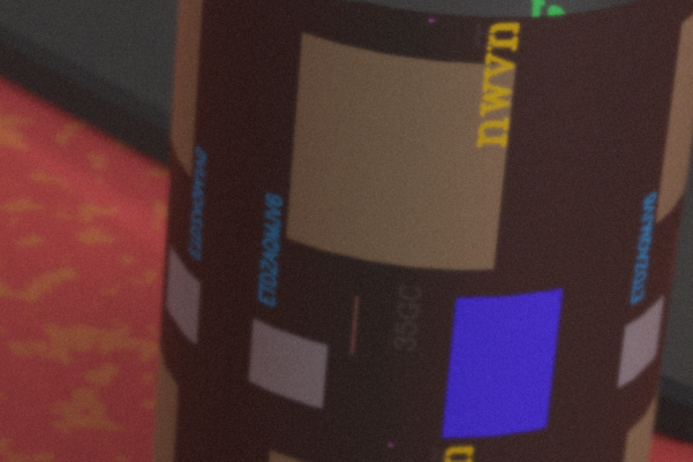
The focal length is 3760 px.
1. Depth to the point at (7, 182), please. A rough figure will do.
Roughly 61 centimetres.
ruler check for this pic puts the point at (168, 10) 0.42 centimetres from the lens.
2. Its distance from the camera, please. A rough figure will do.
About 65 centimetres, going by the photo. Is 0.42 centimetres a typo?
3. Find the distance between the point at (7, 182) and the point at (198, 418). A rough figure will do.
They're about 15 centimetres apart.
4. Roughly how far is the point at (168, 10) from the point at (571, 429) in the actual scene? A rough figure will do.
Straight line: 20 centimetres.
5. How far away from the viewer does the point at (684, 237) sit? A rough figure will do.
That's 59 centimetres.
